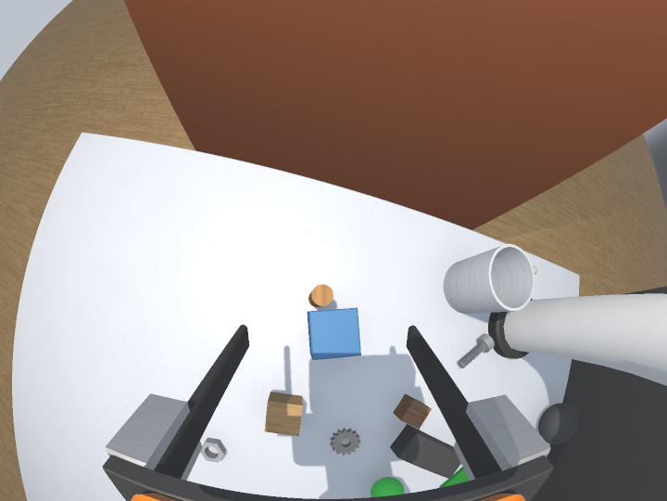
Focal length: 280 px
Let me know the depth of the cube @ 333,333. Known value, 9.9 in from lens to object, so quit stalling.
From what you told me, 9.9 in.
